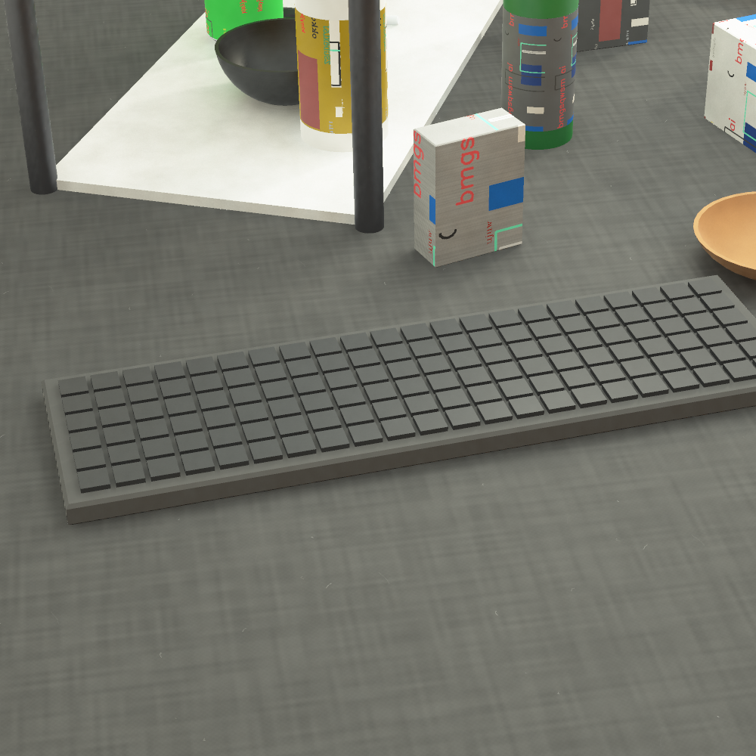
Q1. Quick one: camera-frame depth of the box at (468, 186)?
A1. 1140 mm

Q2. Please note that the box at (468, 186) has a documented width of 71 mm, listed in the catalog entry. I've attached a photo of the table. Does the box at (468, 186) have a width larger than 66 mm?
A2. yes

